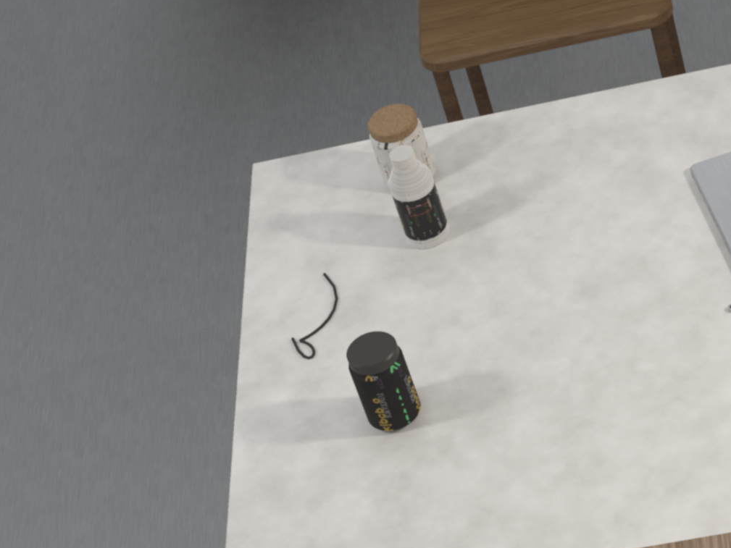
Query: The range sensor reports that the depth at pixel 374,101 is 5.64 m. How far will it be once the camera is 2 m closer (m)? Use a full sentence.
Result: It works out to 3.64 m.
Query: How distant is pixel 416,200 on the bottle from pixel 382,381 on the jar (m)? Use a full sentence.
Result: The 3D distance between pixel 382,381 on the jar and pixel 416,200 on the bottle comes to 0.37 m.
